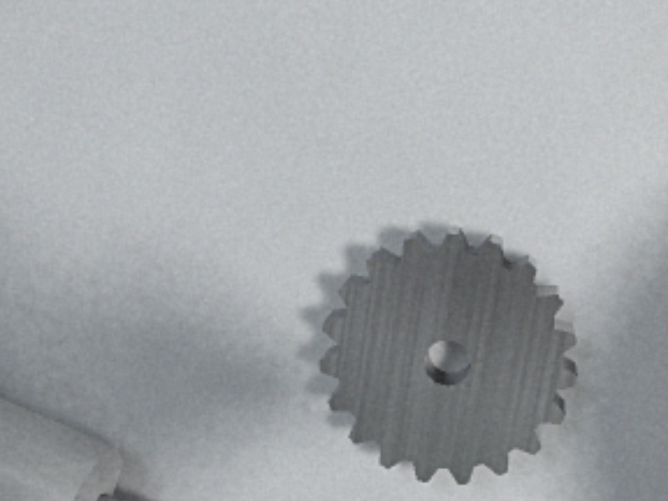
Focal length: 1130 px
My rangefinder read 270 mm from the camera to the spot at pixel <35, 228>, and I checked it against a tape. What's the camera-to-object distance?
270 mm.
